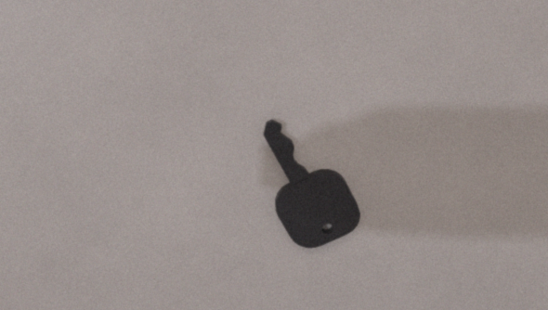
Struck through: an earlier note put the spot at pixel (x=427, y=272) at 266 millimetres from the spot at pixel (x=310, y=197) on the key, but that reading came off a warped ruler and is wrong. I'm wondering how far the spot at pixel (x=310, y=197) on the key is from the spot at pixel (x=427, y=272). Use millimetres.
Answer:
55 millimetres.
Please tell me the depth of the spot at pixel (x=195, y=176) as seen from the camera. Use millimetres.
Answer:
198 millimetres.
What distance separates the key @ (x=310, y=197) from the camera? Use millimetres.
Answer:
199 millimetres.
